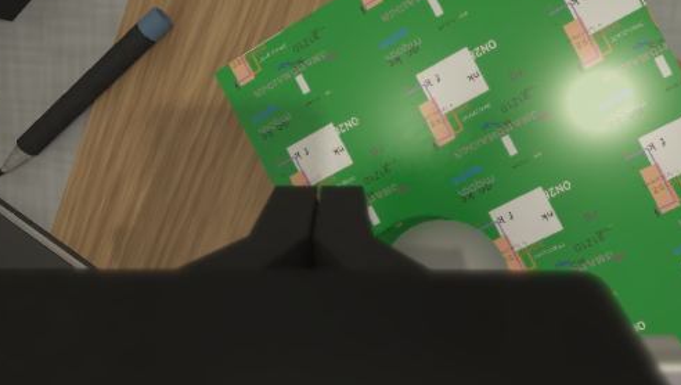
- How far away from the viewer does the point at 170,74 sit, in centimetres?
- The camera is 21.8 centimeters from the point at 170,74.
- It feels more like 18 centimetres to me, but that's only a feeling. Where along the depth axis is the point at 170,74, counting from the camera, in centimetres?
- Roughly 21.8 centimeters.
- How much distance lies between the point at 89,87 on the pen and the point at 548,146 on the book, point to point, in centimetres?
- Looks like 17.8 centimeters.
